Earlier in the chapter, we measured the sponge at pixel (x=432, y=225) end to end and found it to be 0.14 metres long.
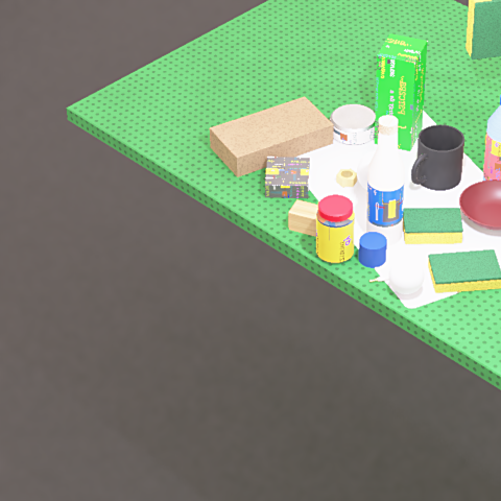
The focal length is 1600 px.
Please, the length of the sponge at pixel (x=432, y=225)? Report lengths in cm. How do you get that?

Physical span = 14.0 cm, as given
So the length is 14.0 cm.
